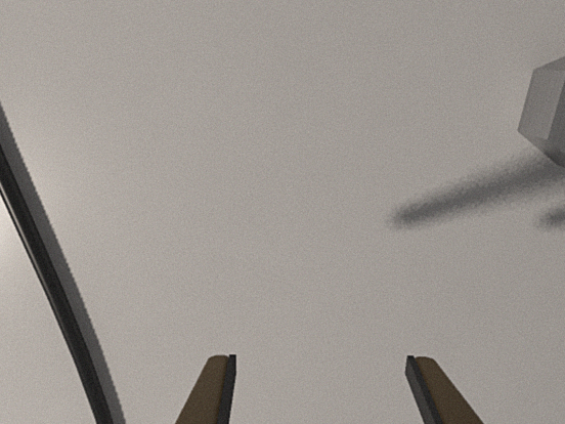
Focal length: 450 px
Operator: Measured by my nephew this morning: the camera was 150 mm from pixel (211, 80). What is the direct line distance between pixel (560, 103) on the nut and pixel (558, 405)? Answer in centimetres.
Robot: 13.6
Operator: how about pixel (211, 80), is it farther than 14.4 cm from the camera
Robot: yes
